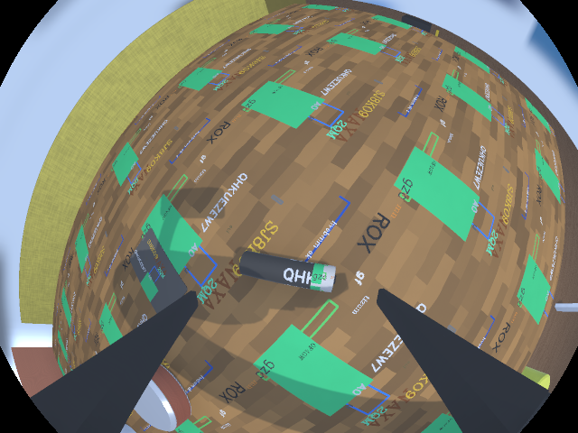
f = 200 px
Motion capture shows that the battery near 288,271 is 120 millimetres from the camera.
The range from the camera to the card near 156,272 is 157 millimetres.
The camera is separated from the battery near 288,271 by 120 millimetres.
